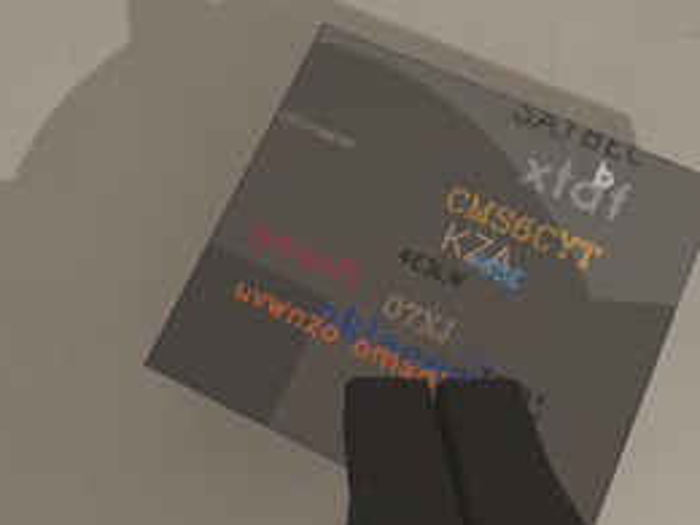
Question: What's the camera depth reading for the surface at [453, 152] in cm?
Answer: 16.3

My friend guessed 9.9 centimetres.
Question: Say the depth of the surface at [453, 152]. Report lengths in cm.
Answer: 16.3

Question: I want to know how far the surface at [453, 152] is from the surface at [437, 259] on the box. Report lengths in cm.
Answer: 2

